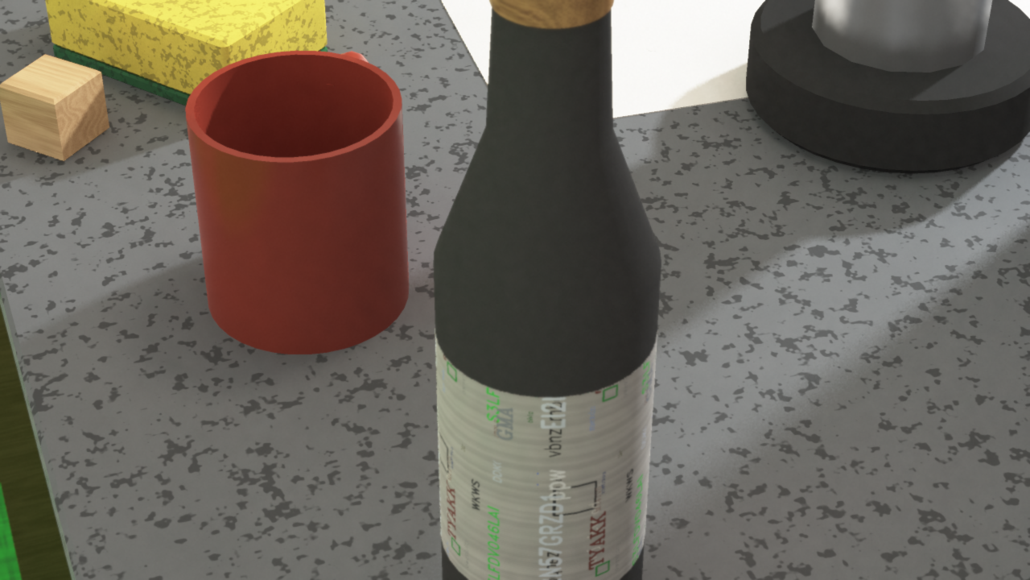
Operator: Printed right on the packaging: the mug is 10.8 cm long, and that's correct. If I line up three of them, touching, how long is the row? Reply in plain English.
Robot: Going by the figure you gave, it's 32.4 cm.
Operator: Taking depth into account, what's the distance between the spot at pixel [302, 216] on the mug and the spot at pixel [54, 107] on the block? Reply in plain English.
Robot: Straight-line distance, the spot at pixel [302, 216] on the mug to the spot at pixel [54, 107] on the block: 16.9 cm.
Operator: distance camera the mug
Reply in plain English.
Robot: The distance from the camera to the mug is 62.2 cm.
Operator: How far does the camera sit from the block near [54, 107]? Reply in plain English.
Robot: In camera coordinates, the block near [54, 107] has a depth of 74 cm.
